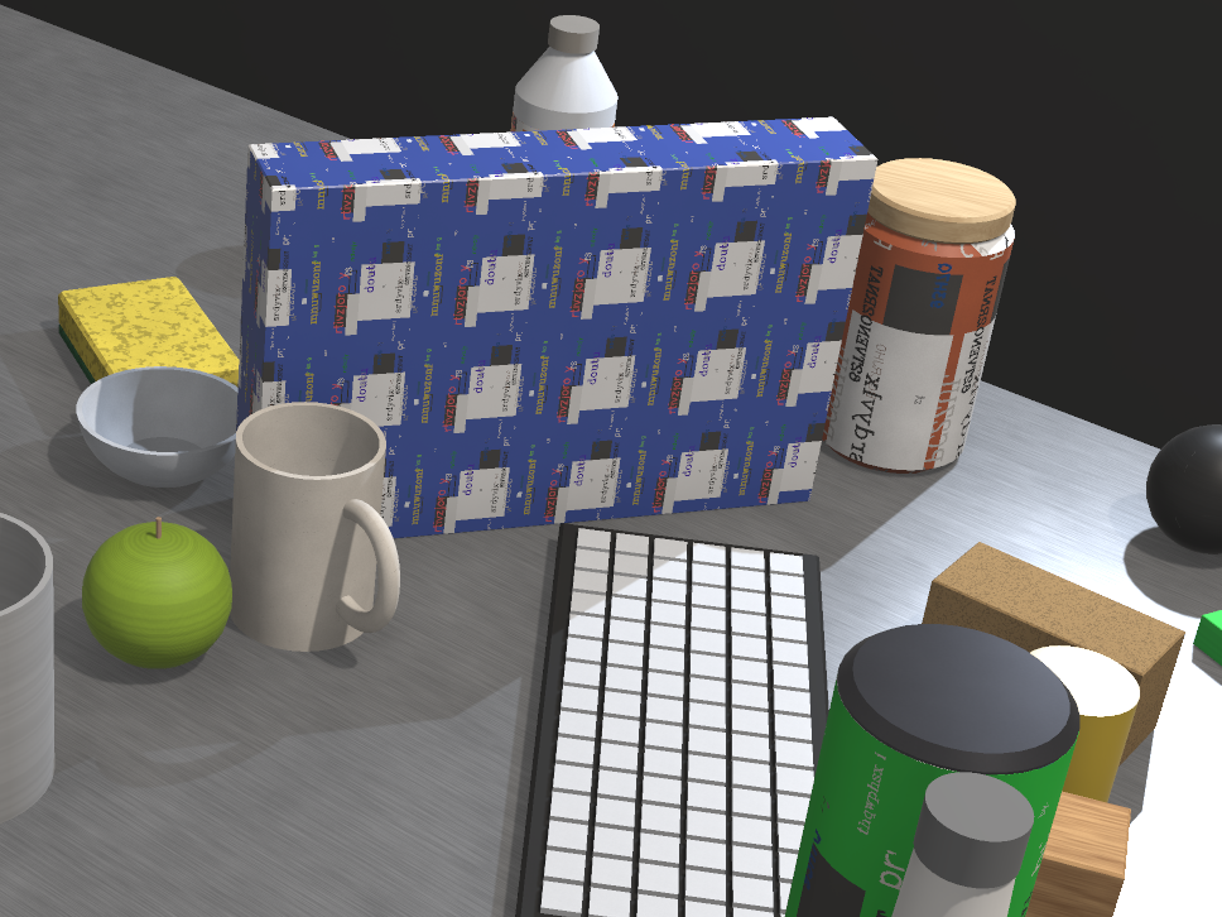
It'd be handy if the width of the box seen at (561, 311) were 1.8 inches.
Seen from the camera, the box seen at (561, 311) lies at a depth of 43.9 inches.
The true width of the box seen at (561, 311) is 8 inches.
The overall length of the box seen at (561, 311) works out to 12.1 inches.
